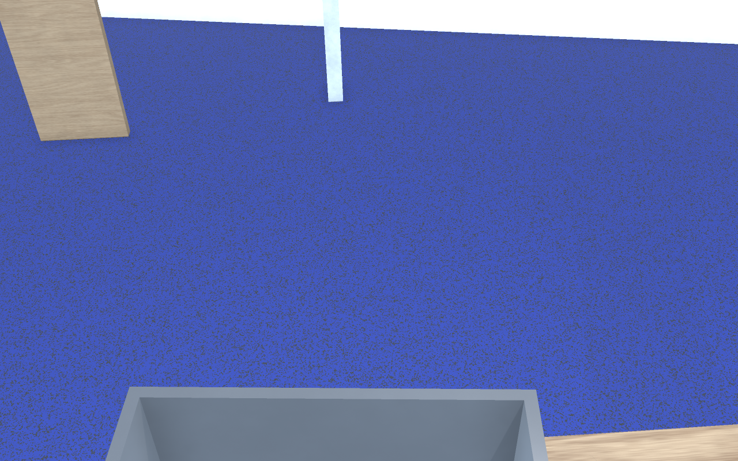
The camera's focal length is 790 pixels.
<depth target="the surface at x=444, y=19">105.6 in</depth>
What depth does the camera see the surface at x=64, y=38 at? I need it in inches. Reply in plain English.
The depth is 80 in.

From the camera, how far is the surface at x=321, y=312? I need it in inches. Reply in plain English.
66.4 in from the camera.

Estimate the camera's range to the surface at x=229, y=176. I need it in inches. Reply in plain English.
It's 81.8 in away.

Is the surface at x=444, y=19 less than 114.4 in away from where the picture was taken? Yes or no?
Yes.

